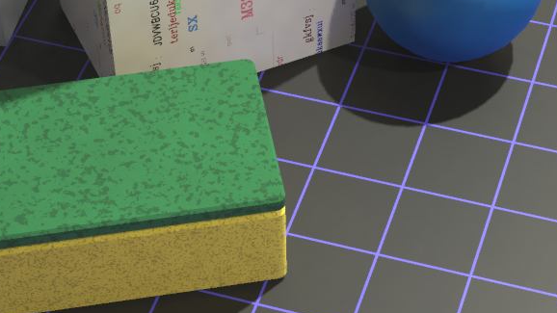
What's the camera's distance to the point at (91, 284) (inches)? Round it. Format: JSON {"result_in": 22}
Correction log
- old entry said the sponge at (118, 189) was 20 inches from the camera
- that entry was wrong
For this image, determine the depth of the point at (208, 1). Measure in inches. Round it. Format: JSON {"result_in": 24}
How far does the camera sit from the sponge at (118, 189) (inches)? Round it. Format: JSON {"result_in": 22}
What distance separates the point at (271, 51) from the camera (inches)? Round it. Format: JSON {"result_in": 25}
